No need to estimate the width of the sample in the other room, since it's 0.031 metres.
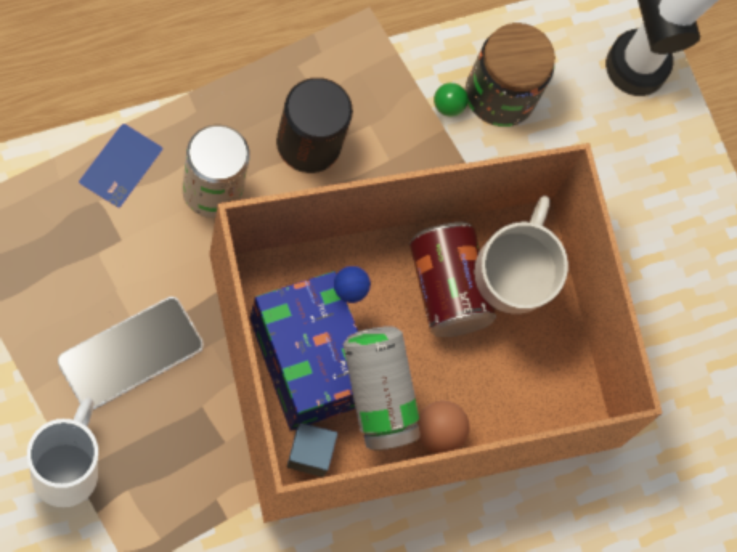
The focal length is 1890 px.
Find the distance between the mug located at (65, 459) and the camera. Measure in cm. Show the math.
True size ≈ 6.8 cm
Edges: (27, 457), (96, 450)
Apparent size = sqrt((96 - 27)^2 + (457 - 450)^2) = 69 px
Distance = focal length * true size / apparent size = 1890 * 6.8 / 69 = 186.3 cm
